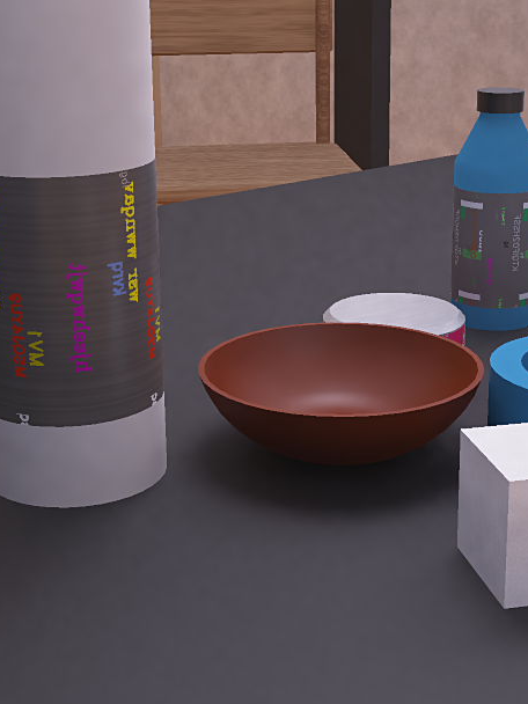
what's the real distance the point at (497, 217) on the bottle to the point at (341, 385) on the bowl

Just about 182mm.

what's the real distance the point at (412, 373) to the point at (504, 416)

About 92mm.

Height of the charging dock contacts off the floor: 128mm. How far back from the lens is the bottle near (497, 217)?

831mm, roughly.

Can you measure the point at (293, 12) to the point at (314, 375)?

That's roughly 1911mm.

